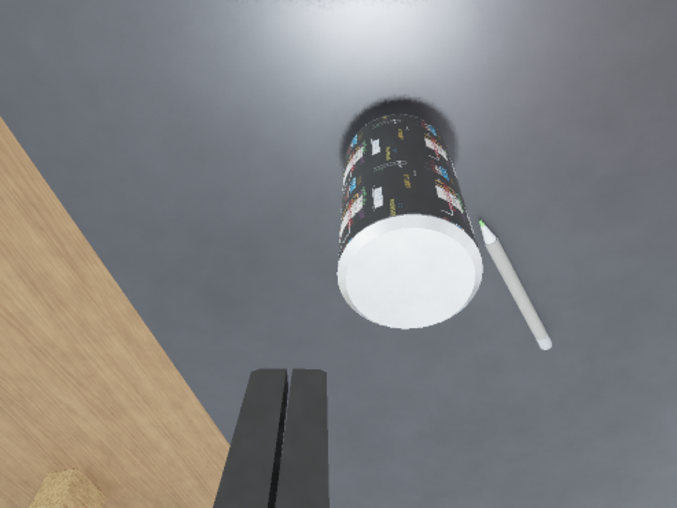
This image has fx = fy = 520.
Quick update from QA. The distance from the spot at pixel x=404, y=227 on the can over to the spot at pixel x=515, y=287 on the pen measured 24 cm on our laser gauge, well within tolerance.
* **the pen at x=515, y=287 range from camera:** 47 cm
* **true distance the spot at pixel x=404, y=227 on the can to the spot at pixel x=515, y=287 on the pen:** 24 cm
